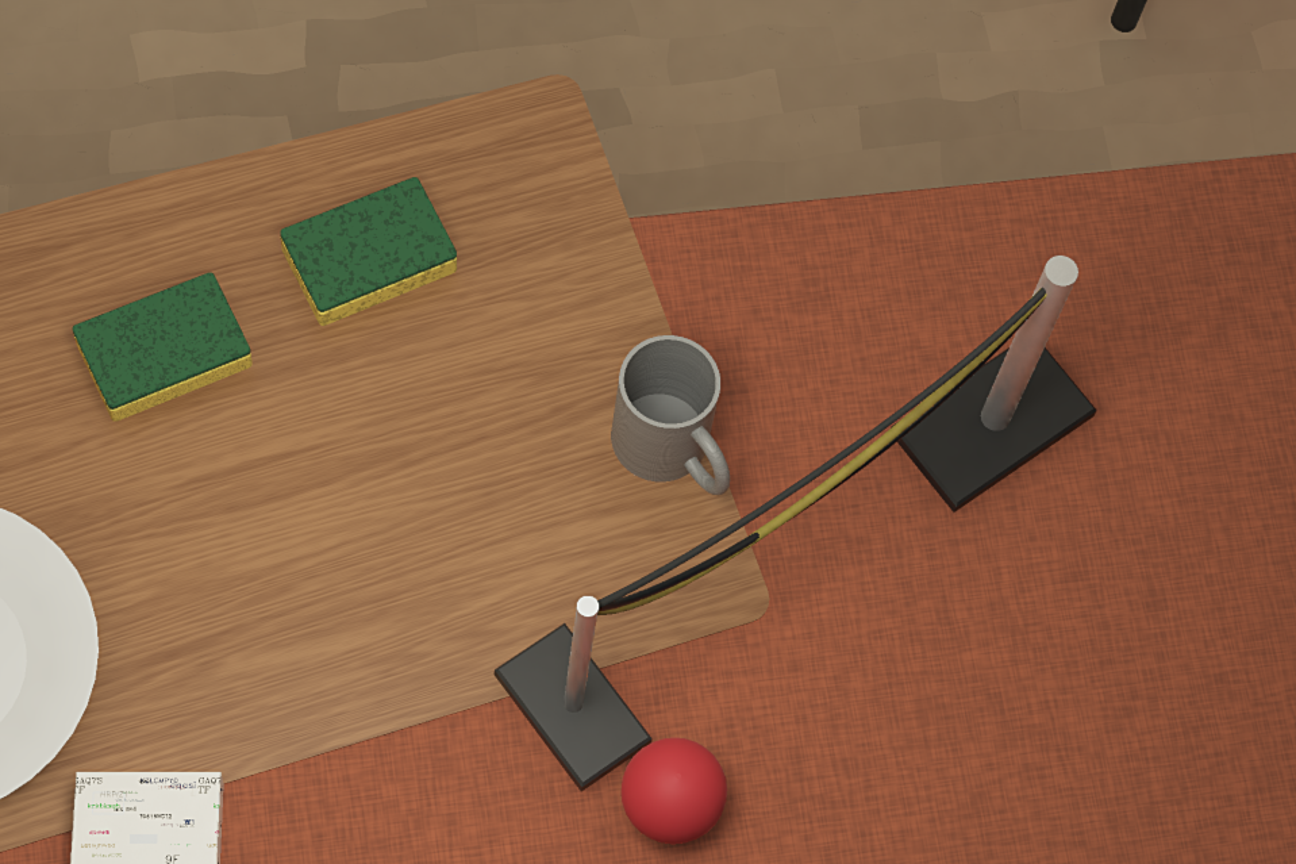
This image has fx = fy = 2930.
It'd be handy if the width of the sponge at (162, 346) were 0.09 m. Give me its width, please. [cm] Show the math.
Depth ≈ 191.1 cm
Opposite edges: (143, 298), (182, 393)
Size in pixels = √((182 − 143)² + (393 − 298)²) = 103 px
Actual size = depth × size in pixels ÷ focal length = 191.1 × 103 ÷ 2930 = 6.7 cm
